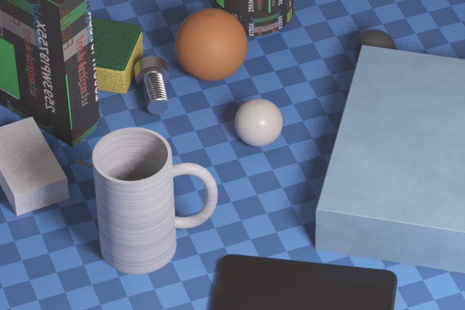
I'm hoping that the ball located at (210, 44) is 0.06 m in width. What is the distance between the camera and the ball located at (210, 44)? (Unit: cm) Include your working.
Real size ≈ 6.5 cm
Endpoints: (175, 44), (247, 44)
Size in pixels = 247 - 175 = 72 px
Focal length ≈ 2090 px
Distance from the camera = focal length · real size / size in pixels = 2090 · 6.5 / 72 = 188.7 cm
